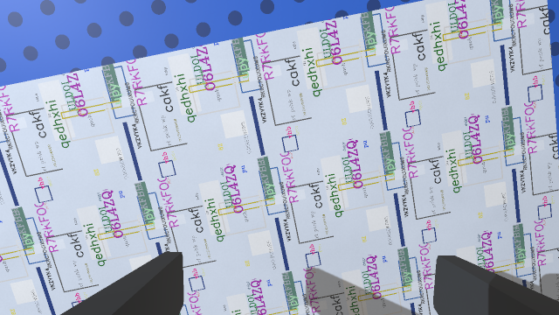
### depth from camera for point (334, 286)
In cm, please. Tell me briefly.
The scene depth at point (334, 286) is 15.5 centimetres.

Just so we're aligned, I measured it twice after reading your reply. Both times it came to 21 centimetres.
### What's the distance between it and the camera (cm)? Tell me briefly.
Measured from the camera, point (334, 286) is 21 centimetres away.

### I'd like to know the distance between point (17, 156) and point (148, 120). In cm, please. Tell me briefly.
As the crow flies, point (17, 156) to point (148, 120) is 8.4 centimetres.

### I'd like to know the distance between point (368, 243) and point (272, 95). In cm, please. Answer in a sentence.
Taking depth into account, point (368, 243) and point (272, 95) are 11.7 centimetres apart.

